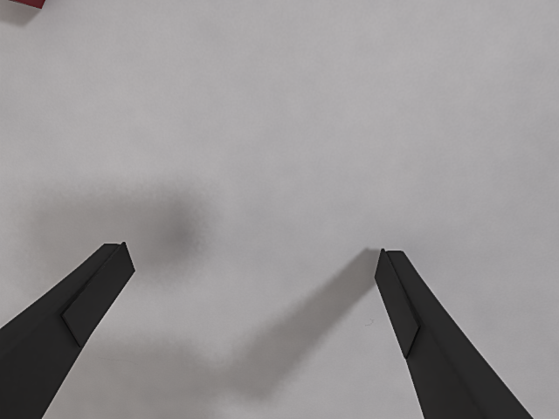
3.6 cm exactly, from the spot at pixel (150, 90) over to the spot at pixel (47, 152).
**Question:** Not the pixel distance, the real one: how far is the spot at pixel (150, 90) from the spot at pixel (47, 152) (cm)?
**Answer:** 3.6 cm

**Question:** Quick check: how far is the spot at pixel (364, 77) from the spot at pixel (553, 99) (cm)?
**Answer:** 3.9 cm

